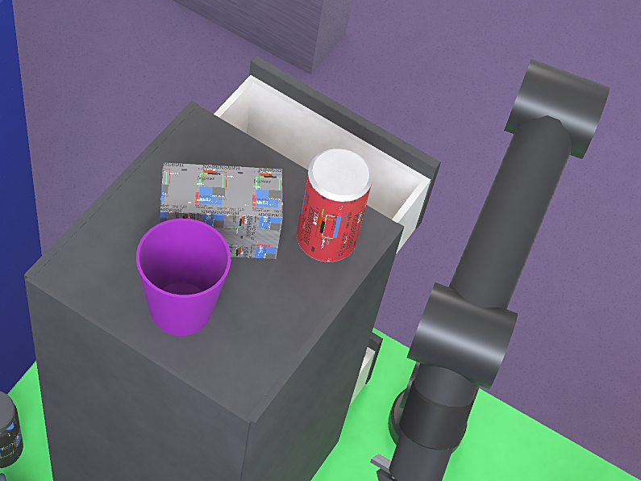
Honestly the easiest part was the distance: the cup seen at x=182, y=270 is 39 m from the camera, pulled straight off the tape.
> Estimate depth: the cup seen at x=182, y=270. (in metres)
Roughly 1.34 m. The 39 m figure must have the wrong number or unit.
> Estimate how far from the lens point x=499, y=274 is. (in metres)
1.38 m
